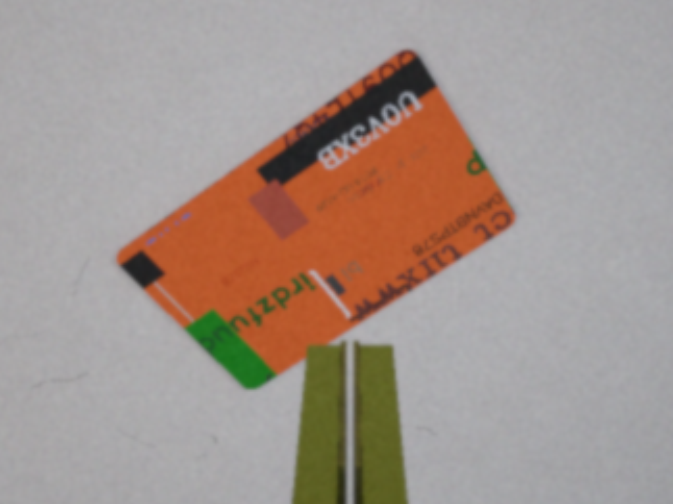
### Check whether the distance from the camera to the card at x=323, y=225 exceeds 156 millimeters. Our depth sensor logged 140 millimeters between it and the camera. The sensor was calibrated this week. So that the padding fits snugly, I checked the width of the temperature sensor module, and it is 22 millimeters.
no

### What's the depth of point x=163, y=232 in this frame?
136 millimeters

